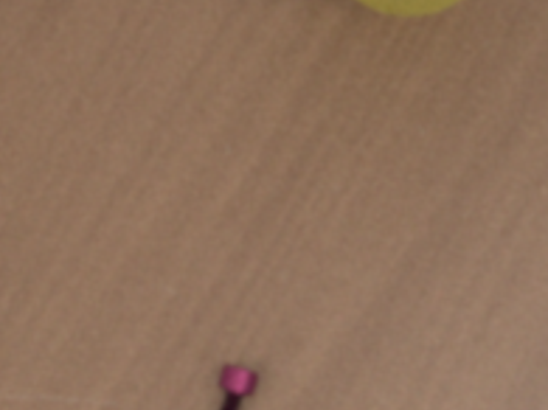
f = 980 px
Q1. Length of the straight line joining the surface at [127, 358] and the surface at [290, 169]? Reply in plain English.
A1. I get 84 millimetres.

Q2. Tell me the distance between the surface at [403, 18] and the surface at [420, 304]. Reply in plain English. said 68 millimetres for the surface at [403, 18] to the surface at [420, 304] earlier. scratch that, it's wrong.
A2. That's roughly 100 millimetres.

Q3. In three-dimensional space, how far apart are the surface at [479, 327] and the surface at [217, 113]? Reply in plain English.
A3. Approximately 114 millimetres.

